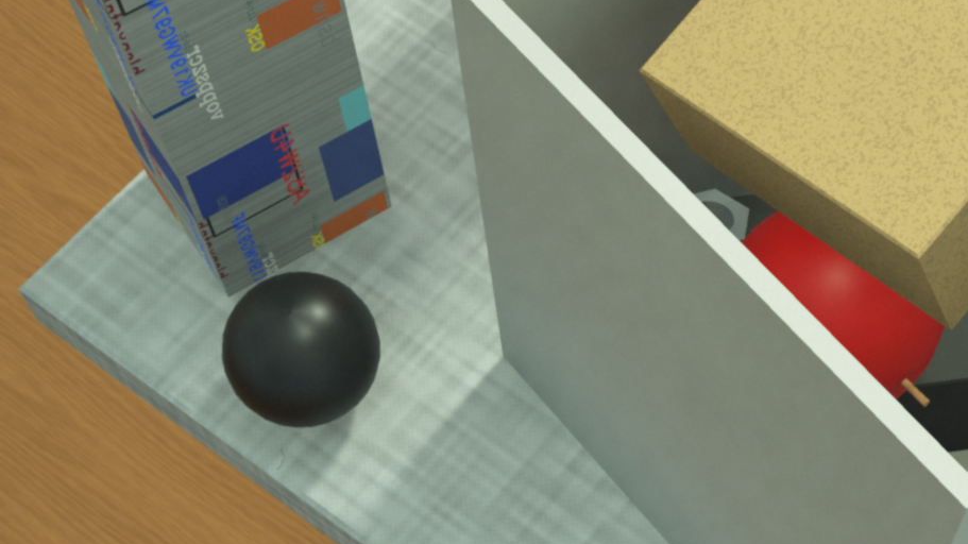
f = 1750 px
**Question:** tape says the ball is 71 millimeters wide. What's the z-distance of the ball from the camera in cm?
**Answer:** 78.2 centimetres

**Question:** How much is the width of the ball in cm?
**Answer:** 7.1 centimetres

